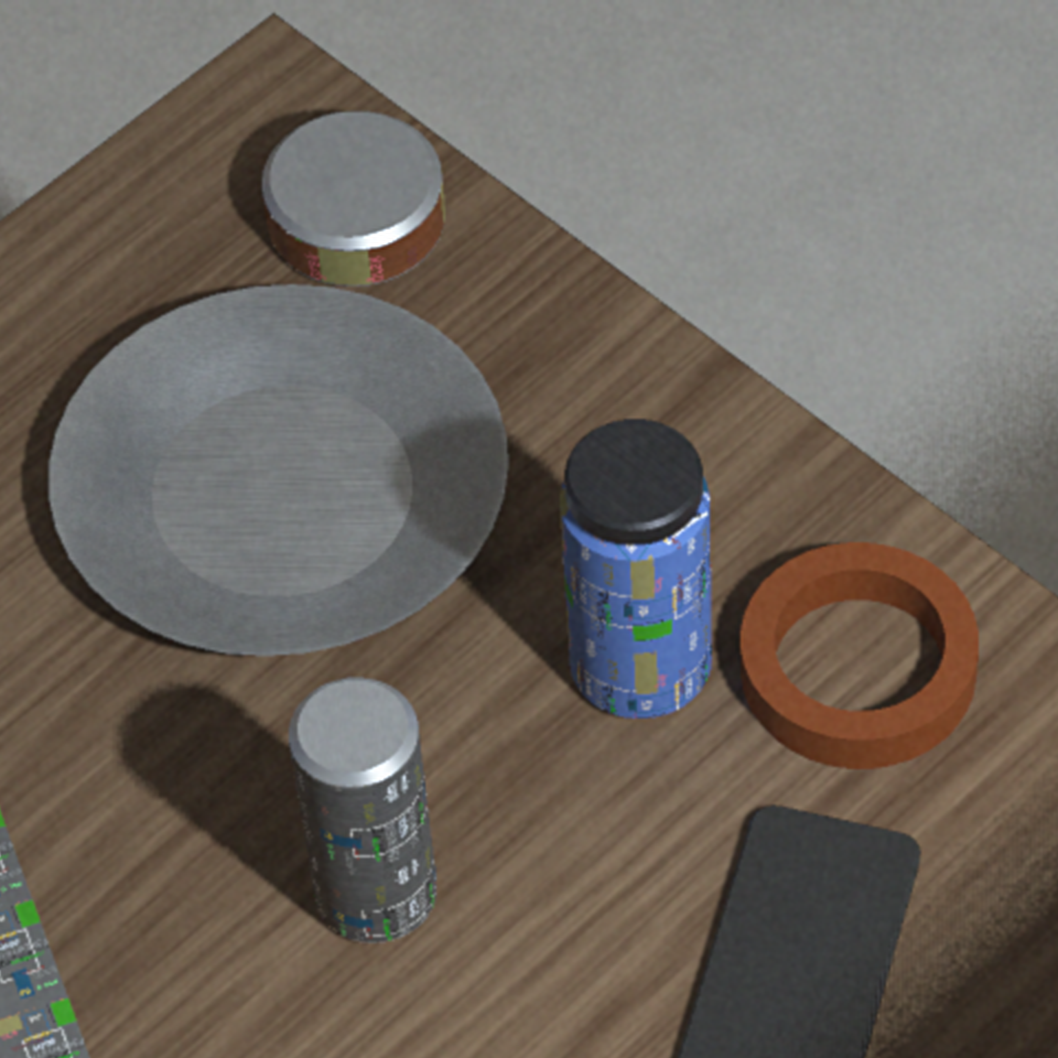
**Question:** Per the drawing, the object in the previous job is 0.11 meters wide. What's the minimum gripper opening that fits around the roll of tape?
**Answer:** about 0.1 meters

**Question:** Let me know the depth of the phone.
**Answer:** about 1.87 meters

